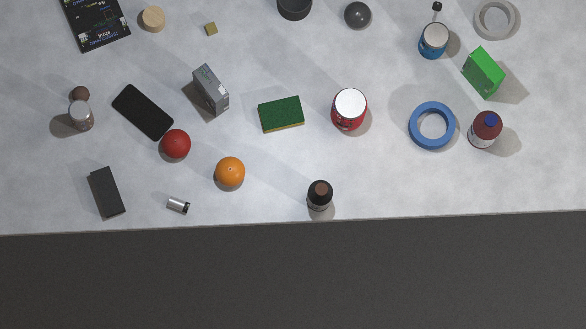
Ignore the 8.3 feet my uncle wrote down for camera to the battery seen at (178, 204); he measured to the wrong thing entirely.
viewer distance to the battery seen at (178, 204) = 15.5 feet.
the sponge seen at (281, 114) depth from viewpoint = 15.6 feet.
